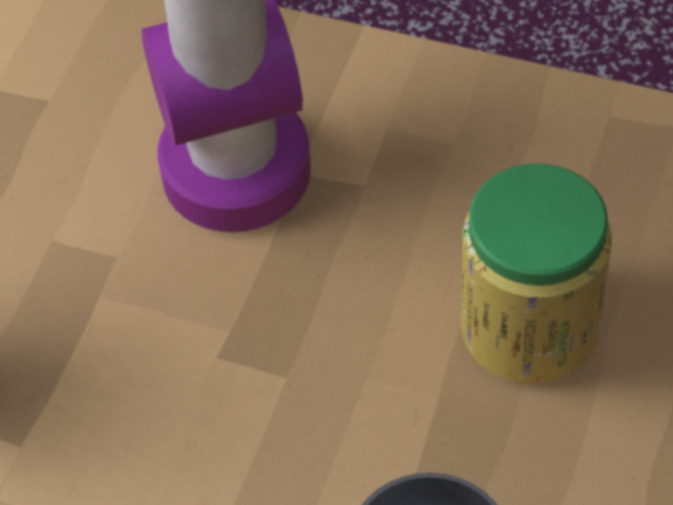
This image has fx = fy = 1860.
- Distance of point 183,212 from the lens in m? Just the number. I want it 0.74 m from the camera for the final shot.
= 1.267
